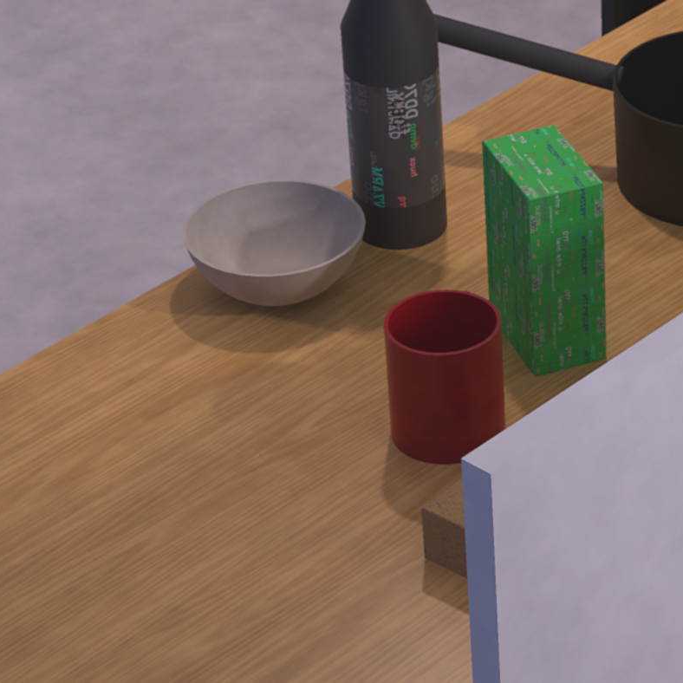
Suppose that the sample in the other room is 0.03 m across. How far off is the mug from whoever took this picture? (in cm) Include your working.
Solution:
Real size: about 12.9 cm
Edges: (441, 289), (448, 463)
Size in pixels = sqrt((448 - 441)^2 + (463 - 289)^2) = 174 px
Focal length: about 3100 px
Distance = focal length * real size / size in pixels = 3100 * 12.9 / 174 = 229.8 cm
